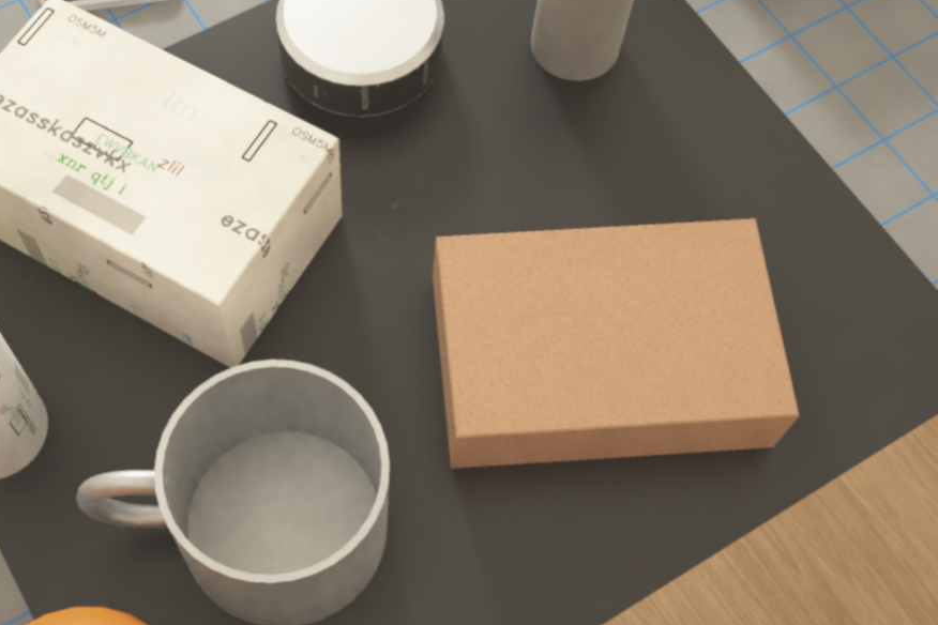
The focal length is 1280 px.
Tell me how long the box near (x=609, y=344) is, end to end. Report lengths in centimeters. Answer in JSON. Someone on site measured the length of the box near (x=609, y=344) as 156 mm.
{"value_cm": 15.6}
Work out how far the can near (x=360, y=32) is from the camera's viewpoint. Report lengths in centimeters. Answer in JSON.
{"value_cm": 66.2}
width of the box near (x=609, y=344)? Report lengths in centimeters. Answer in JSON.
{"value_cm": 10.9}
